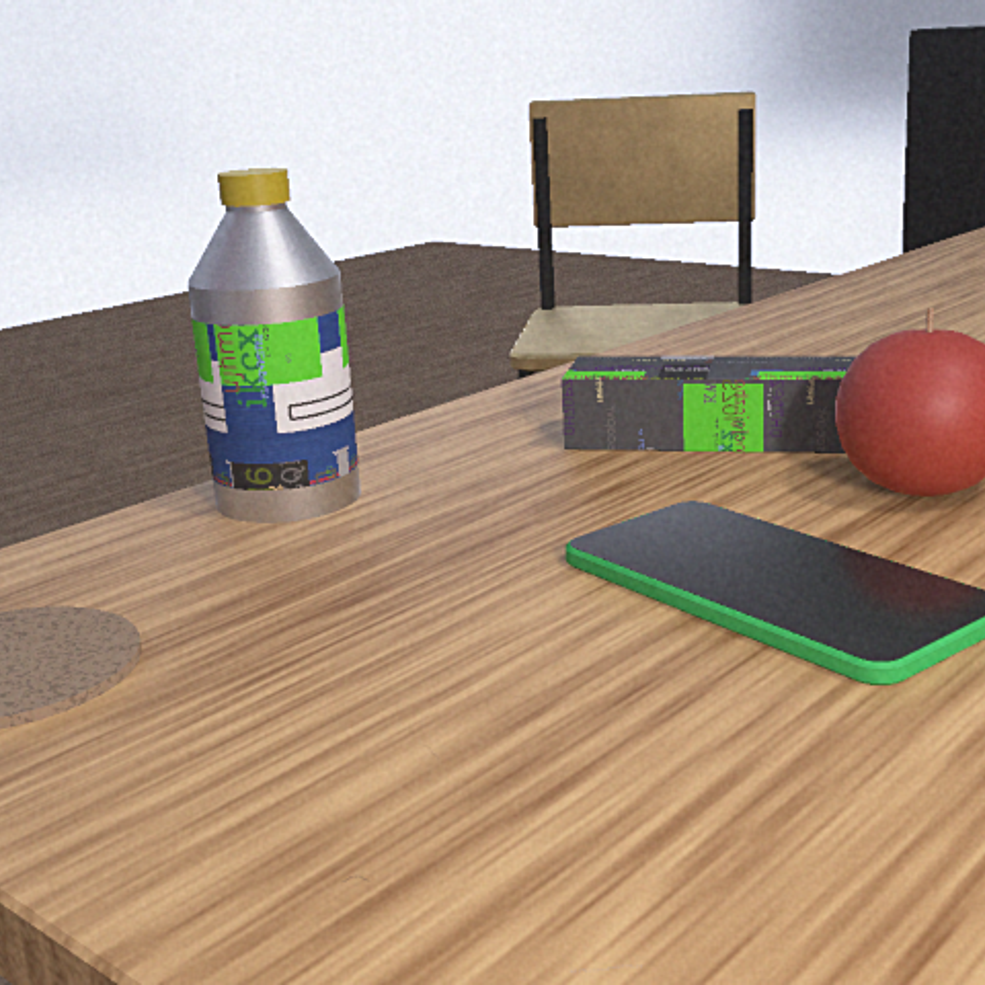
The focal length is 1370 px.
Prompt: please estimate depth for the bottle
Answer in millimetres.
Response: 583 mm

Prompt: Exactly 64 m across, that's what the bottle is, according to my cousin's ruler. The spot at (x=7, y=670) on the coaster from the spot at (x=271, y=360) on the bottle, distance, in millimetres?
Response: 179 mm

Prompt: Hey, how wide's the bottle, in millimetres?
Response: I think there's been a mix-up: it looks like 64 mm, not 64 m.

